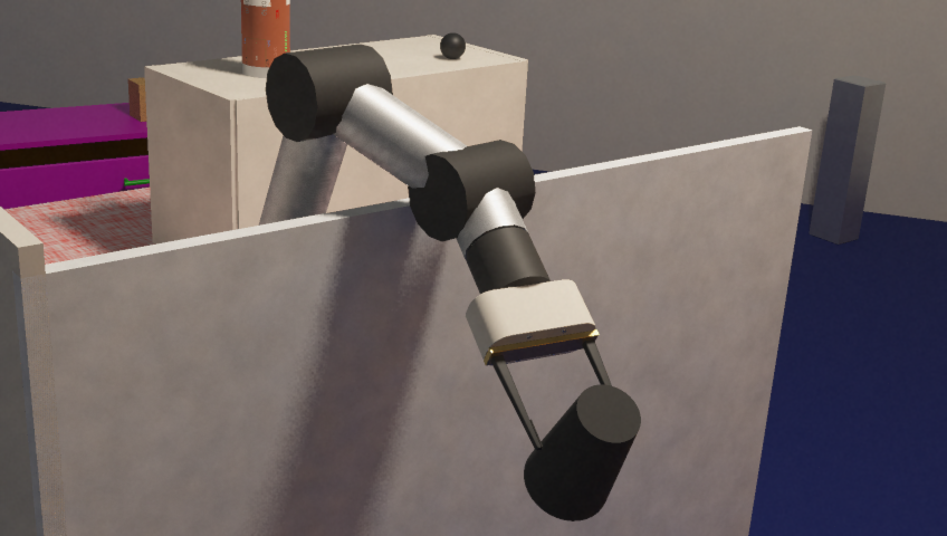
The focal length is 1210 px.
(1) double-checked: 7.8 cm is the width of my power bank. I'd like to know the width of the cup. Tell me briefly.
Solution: Width-wise, the cup comes in at 6.6 cm.
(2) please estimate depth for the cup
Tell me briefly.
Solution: The depth of the cup is 96.1 cm.
